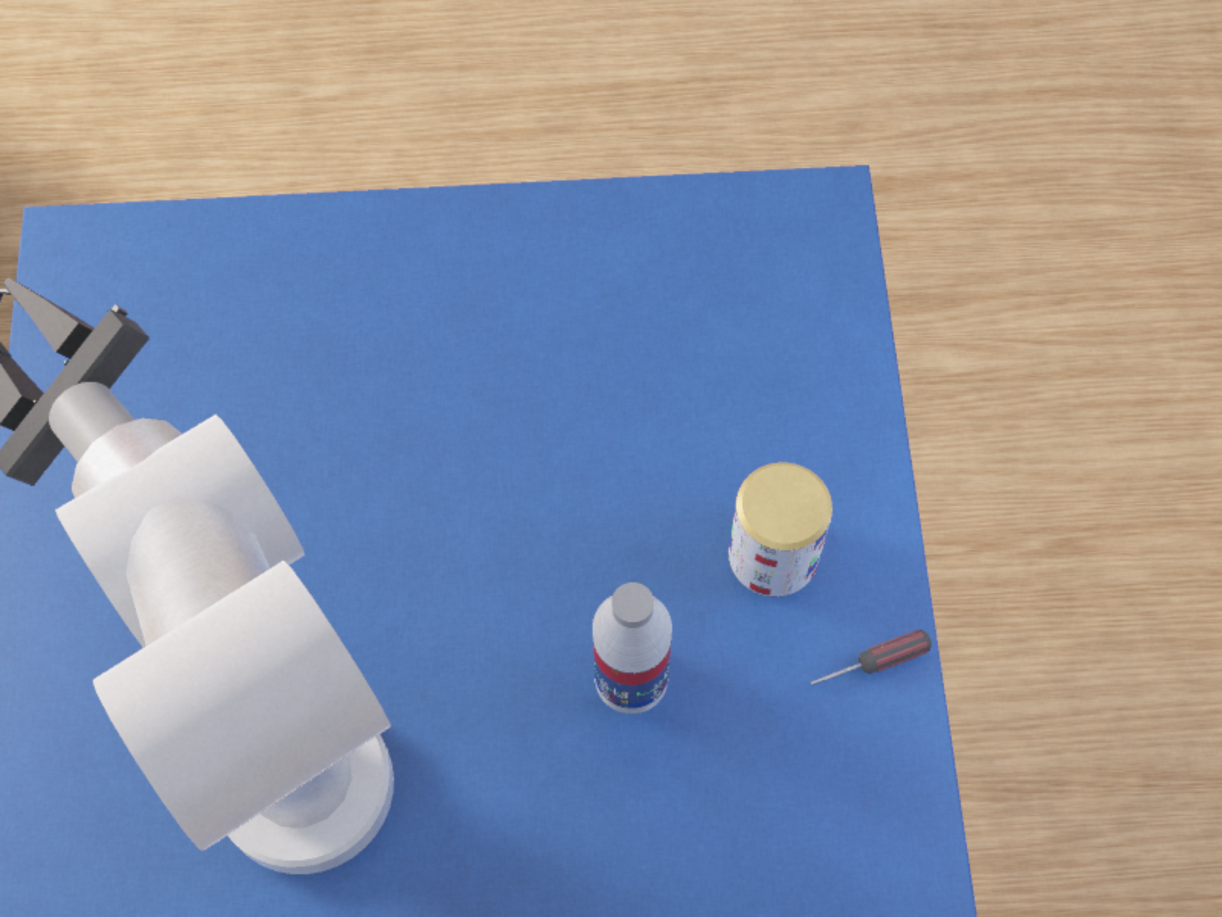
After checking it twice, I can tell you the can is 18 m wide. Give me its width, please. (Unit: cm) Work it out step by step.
18 m can't be right, so I'll go by the picture.
Depth ≈ 130.4 cm
Edge pixels: (734, 520), (824, 538)
Size in pixels = √((824 - 734)² + (538 - 520)²) = 92 px
Focal length ≈ 1700 px
Actual size = depth × size in pixels / focal length = 130.4 × 92 / 1700 = 7.1 cm
